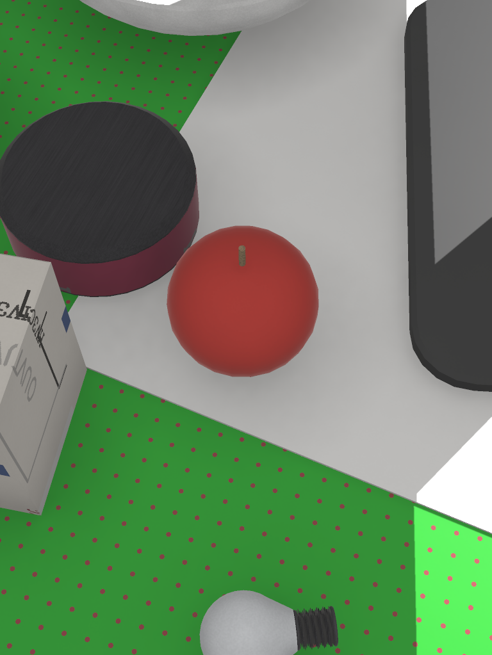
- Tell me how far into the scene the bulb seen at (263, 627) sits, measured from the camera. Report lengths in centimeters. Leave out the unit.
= 31.8
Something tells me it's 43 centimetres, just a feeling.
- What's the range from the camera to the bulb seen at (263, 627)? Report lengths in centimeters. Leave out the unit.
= 31.8
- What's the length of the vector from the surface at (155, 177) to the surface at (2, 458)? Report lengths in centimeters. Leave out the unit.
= 14.1
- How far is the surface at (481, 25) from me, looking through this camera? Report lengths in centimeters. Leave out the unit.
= 47.5
